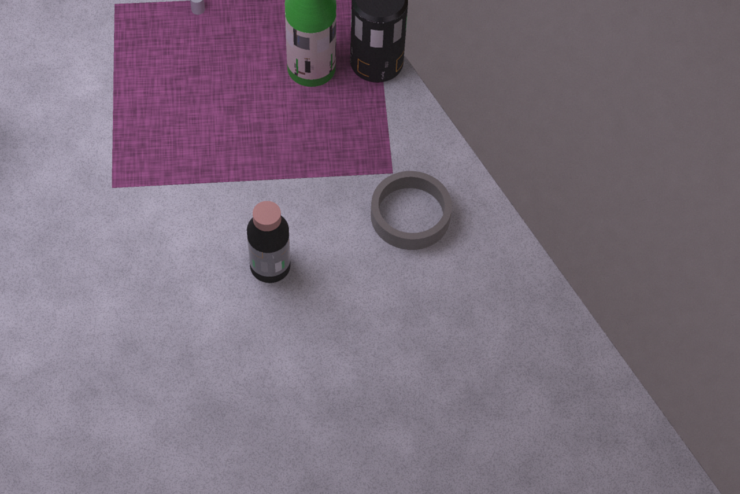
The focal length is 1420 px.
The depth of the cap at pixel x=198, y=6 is 177 centimetres.
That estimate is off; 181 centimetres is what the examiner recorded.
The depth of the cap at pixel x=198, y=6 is 181 centimetres.
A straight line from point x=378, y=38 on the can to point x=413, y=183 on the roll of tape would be 18 centimetres long.
